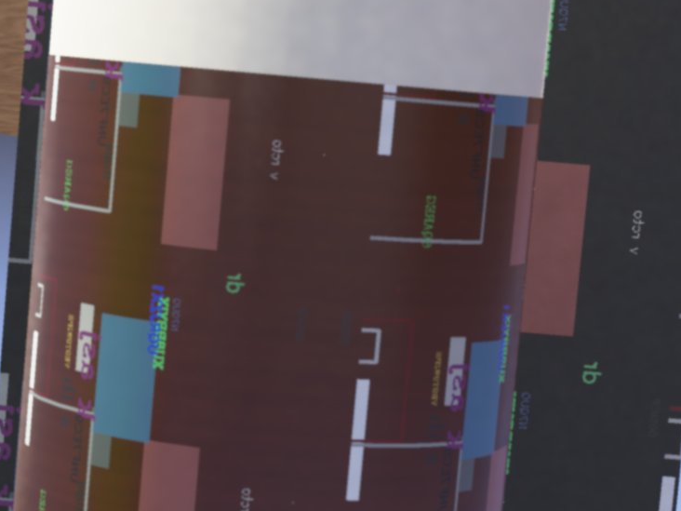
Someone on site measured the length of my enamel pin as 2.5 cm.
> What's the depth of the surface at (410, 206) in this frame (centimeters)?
38.2
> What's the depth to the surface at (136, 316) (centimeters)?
38.4
